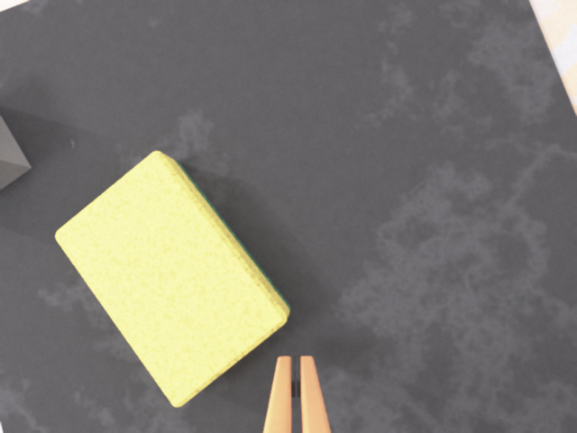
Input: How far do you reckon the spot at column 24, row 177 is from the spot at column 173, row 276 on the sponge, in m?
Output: 0.109 m
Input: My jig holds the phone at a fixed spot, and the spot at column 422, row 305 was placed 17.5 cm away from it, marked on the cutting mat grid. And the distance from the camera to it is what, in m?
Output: 0.175 m
